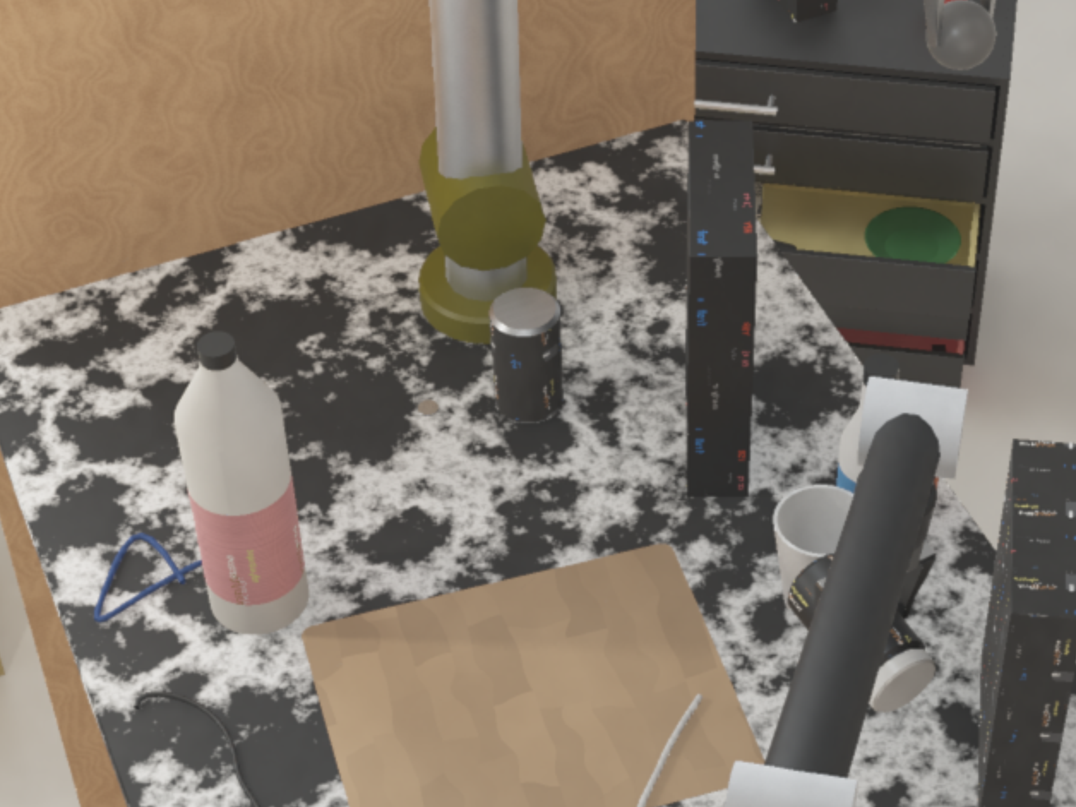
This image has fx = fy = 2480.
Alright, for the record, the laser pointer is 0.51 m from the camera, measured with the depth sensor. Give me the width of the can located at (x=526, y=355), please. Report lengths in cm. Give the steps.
Depth ~ 231.7 cm
Endpoints: (493, 356), (561, 354)
Size in pixels = sqrt((561 - 493)**2 + (356 - 354)**2) = 68 px
Physical size = depth * size in pixels / focal length = 231.7 * 68 / 2480 = 6.4 cm
